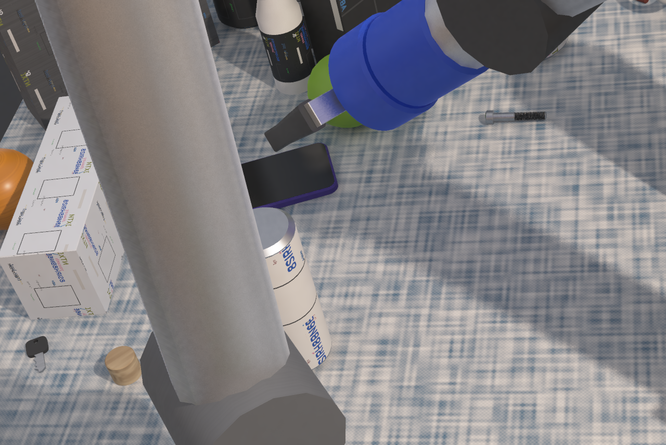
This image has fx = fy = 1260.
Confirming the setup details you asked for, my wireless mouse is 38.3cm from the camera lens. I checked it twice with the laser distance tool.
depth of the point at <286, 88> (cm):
122.6
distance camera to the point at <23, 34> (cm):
119.7
